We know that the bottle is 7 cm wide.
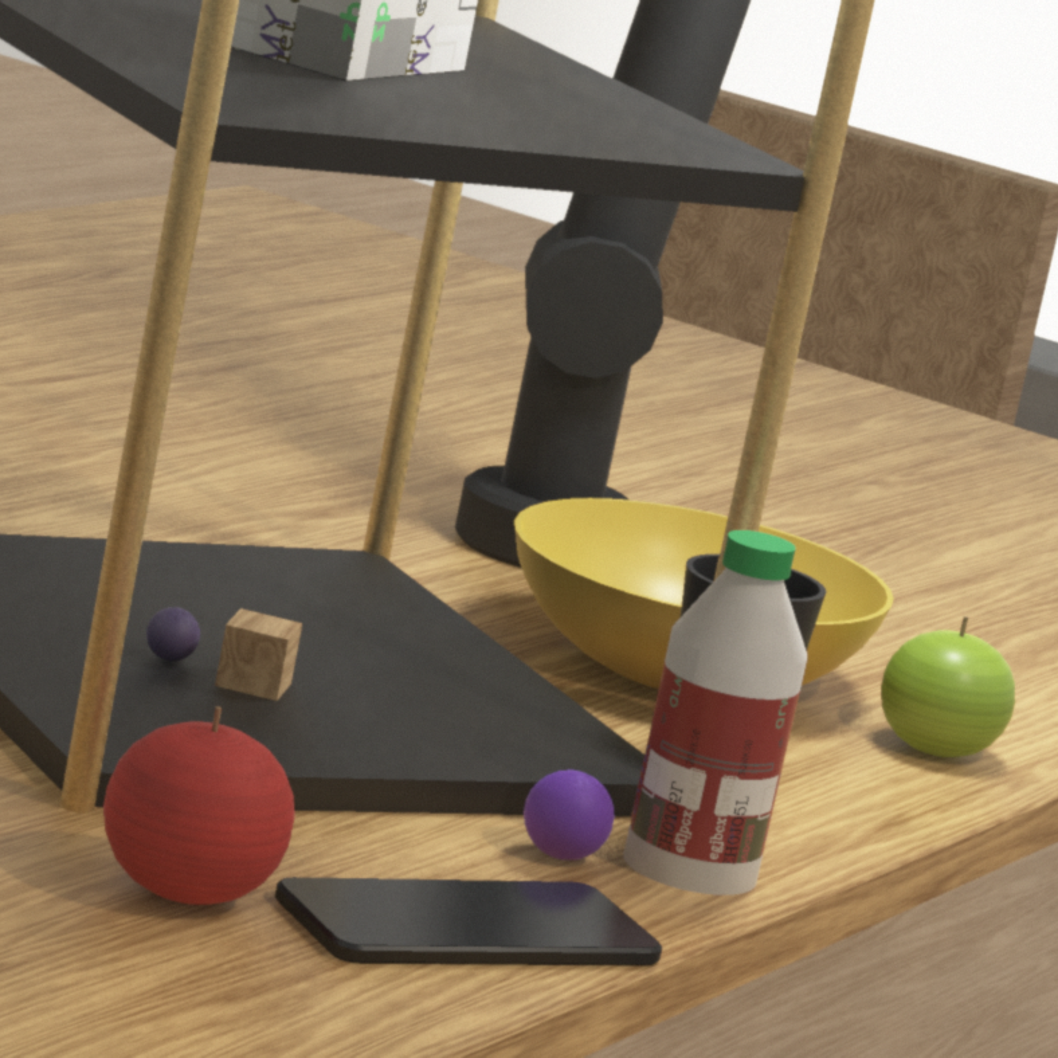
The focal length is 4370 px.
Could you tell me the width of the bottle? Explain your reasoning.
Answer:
Real size = 7.0 cm (given)
So the width is 7.0 cm.
